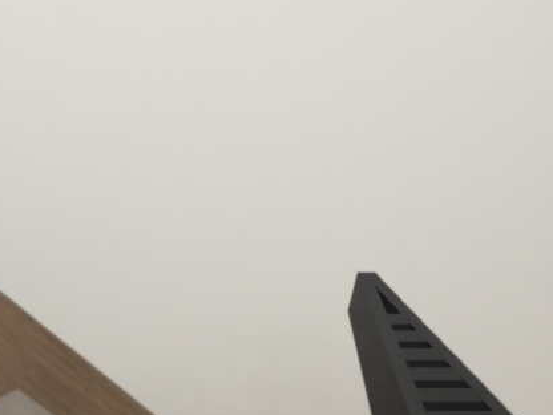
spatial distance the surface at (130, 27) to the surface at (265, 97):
0.089 m
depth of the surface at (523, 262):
0.493 m
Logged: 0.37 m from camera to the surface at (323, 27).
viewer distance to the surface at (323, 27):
0.37 m
